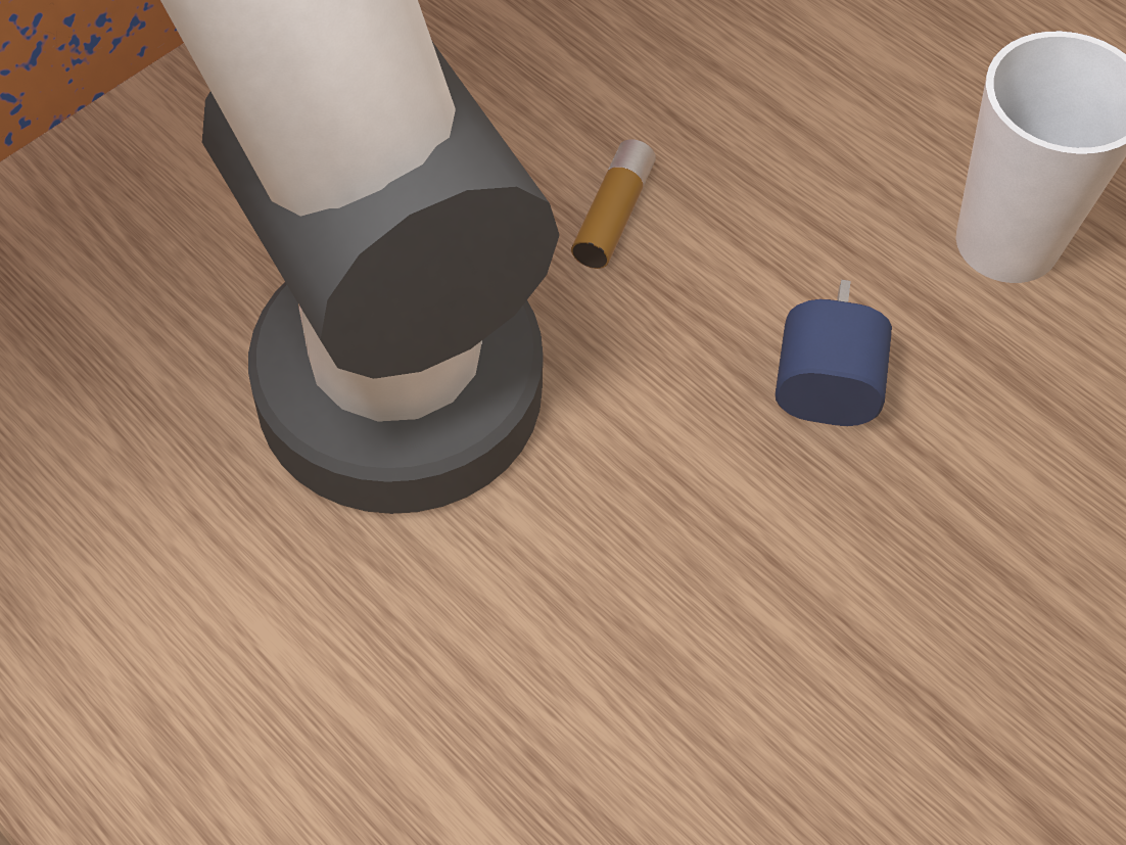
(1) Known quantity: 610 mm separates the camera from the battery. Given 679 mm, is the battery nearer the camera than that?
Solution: Yes
